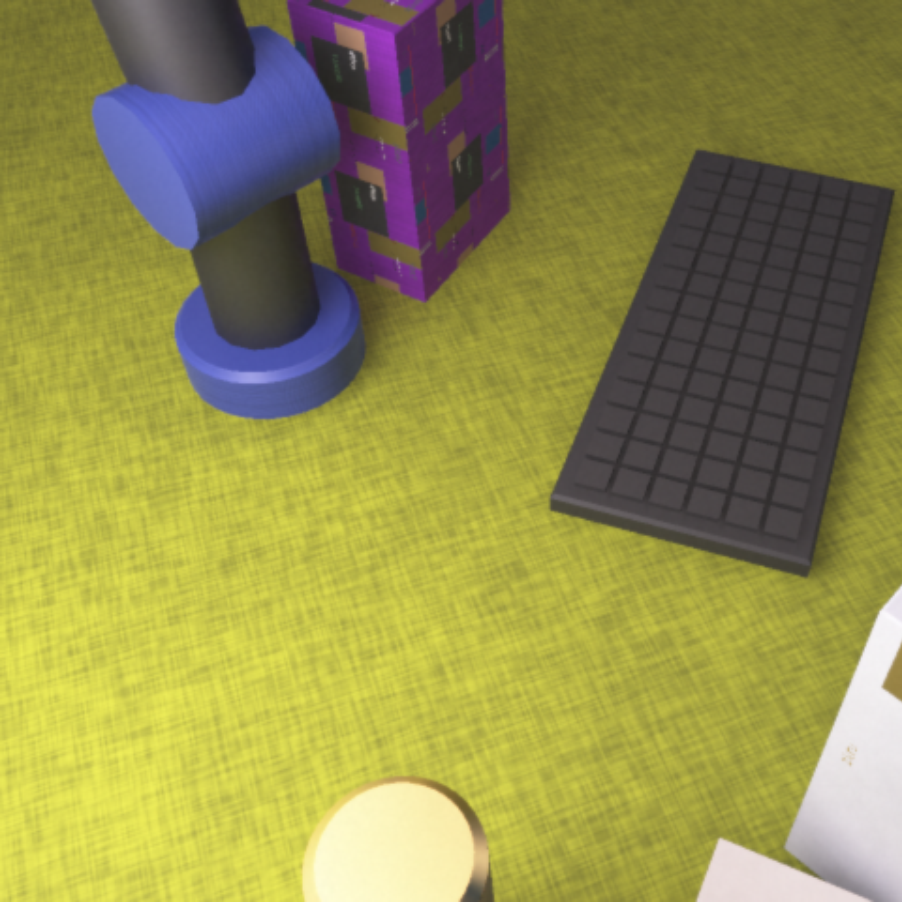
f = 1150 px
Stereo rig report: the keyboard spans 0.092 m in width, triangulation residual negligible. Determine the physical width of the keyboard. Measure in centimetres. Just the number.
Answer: 9.2
